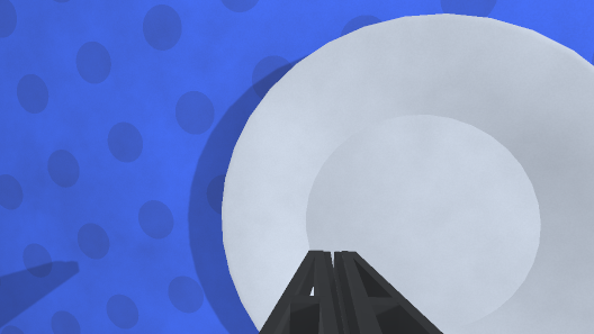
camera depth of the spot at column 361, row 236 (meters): 0.211
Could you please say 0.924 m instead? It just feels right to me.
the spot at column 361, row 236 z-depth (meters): 0.211
